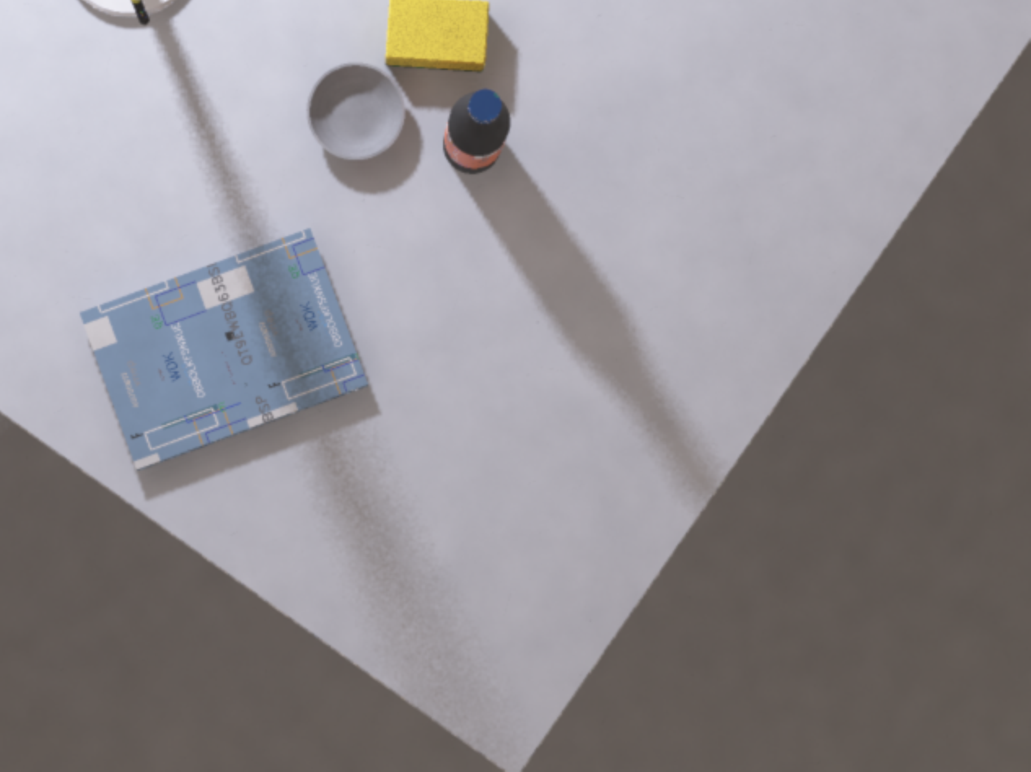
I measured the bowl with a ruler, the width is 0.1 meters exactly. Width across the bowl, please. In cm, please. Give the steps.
Actual span ≈ 10.0 cm, as given
So the width is 10.0 cm.
